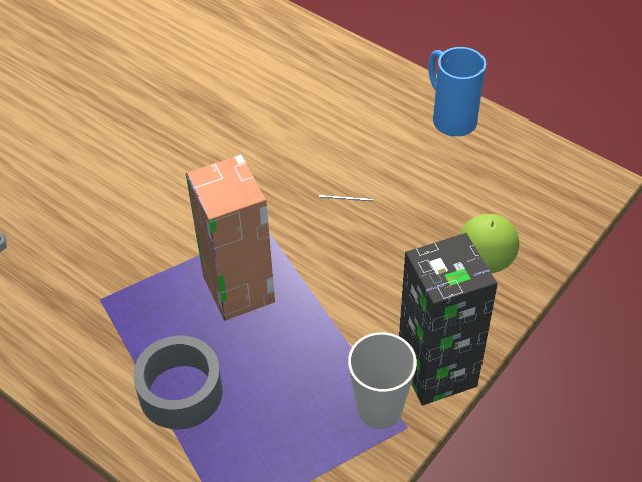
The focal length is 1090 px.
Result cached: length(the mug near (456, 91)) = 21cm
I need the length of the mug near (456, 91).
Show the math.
Physical size ≈ 21.0 cm (given)
Answer: 21.0 cm
